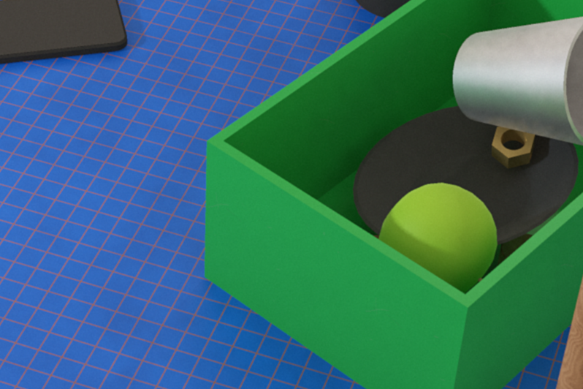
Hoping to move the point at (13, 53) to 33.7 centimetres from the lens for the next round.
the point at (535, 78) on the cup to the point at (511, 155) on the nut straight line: 7.7 centimetres
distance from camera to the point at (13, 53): 125.9 centimetres
